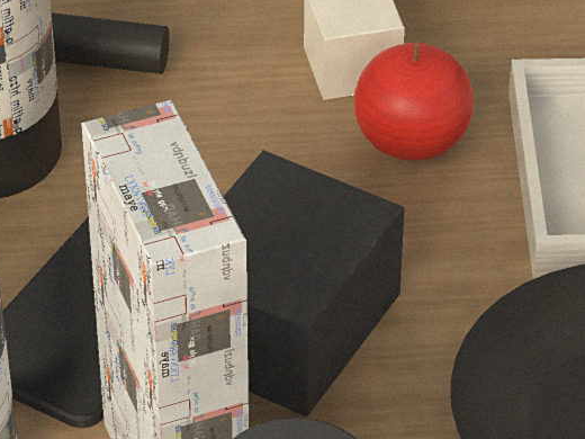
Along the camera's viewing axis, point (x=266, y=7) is 139.7 centimetres out.
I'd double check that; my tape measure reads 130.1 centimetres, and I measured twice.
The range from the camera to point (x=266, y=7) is 130.1 centimetres.
